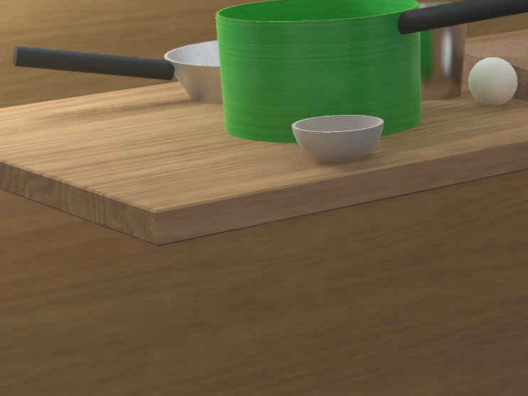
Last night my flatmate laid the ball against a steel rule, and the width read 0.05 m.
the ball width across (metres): 0.05
